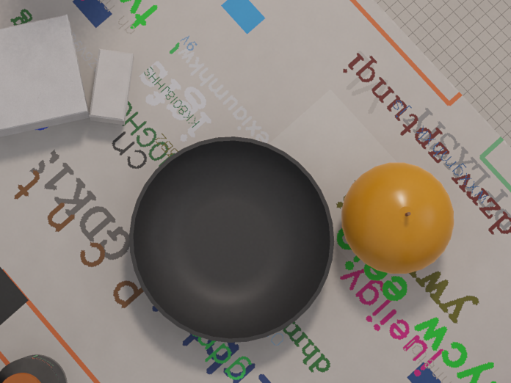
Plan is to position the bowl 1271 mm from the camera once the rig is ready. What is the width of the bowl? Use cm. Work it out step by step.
Distance from the camera ≈ 101.6 cm
Edges: (140, 193), (323, 285)
Apparent size = √((323 - 140)² + (285 - 193)²) = 205 px
Focal length ≈ 1360 px
True size = distance from the camera · apparent size / focal length = 101.6 · 205 / 1360 = 15.3 cm
